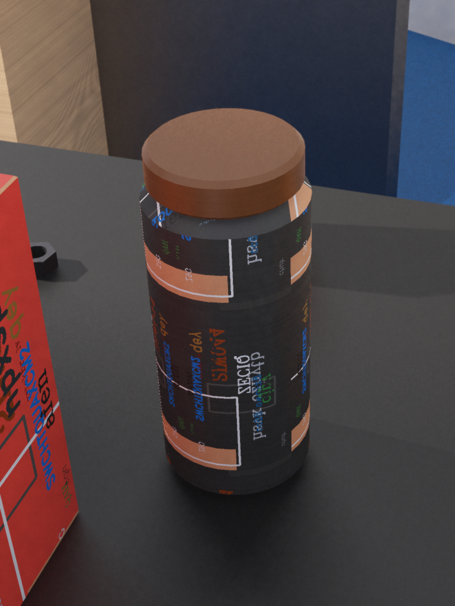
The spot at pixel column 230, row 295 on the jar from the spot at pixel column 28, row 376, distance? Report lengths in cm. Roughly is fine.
Roughly 8 cm.
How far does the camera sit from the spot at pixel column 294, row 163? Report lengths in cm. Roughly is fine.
Roughly 35 cm.
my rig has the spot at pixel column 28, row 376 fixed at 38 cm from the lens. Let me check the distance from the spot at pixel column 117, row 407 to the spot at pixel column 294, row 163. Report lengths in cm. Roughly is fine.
Roughly 18 cm.
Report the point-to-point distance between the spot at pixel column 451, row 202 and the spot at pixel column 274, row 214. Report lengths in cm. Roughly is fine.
Roughly 217 cm.
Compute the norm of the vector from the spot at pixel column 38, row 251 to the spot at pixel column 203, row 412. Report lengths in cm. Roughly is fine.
Roughly 22 cm.
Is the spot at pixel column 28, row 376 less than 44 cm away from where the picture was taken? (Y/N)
Y.
